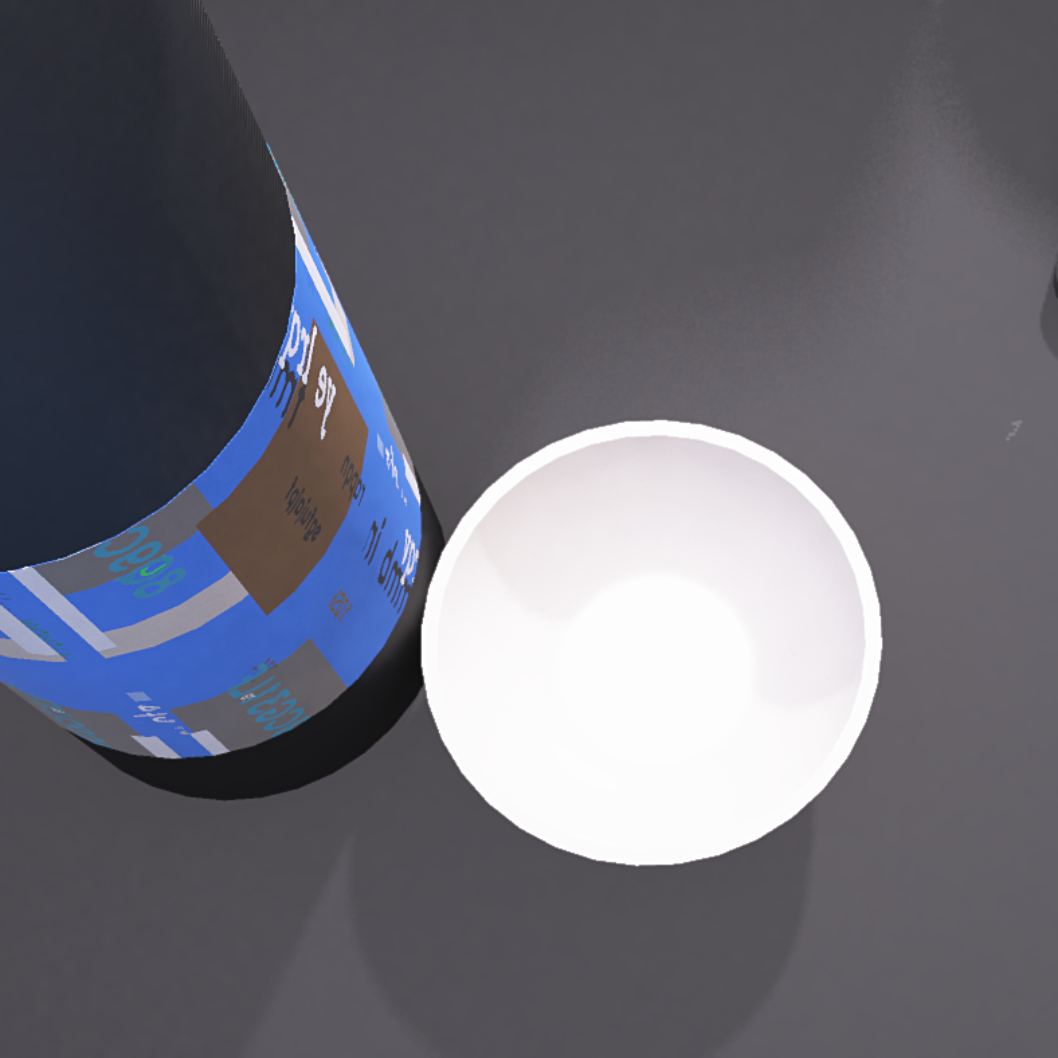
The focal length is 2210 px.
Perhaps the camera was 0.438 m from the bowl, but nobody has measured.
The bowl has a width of 0.089 m.
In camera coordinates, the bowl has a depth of 0.452 m.
